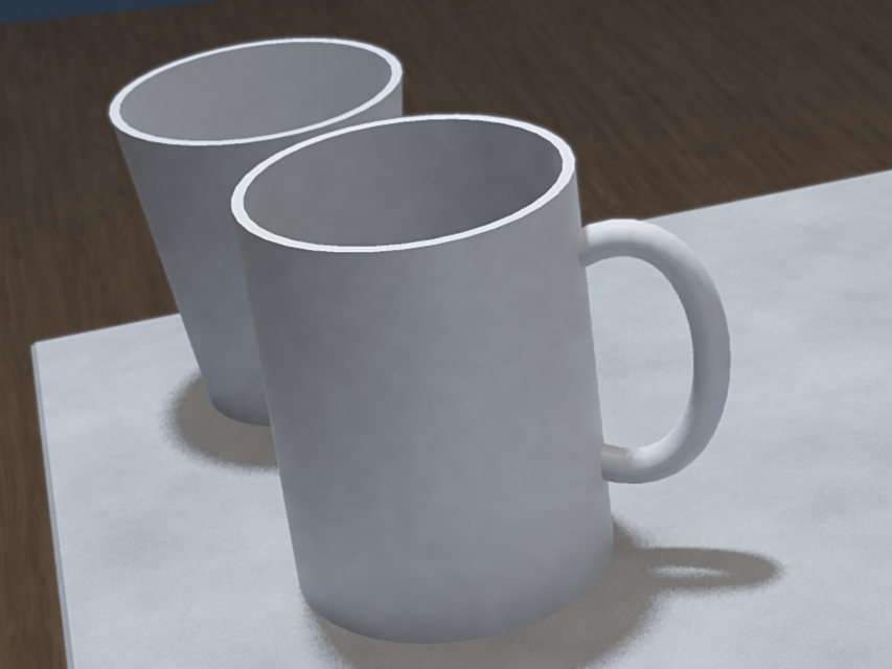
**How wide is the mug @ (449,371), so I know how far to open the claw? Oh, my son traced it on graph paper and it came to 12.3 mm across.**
Roughly 12.3 centimetres. The 12.3 mm figure must have the wrong number or unit.

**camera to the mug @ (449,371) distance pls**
55.6 centimetres.

